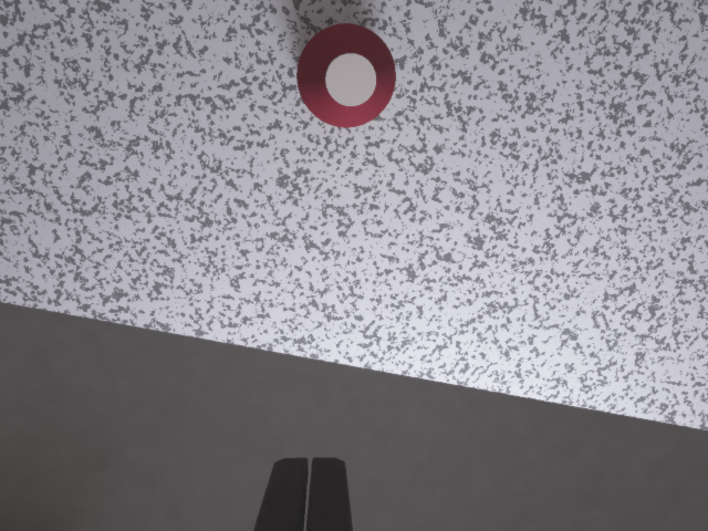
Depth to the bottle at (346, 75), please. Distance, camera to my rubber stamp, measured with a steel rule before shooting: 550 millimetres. Looks like 351 millimetres.
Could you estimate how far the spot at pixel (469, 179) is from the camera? I'd estimate 550 millimetres.
